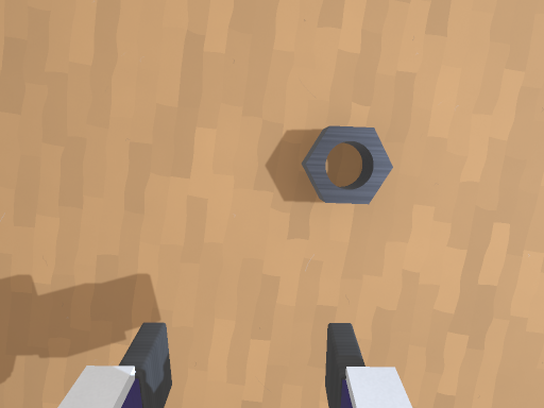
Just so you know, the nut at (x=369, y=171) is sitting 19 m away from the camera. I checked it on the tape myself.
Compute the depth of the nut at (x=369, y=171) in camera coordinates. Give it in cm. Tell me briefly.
Roughly 19.3 centimeters. The 19 m figure must have the wrong number or unit.
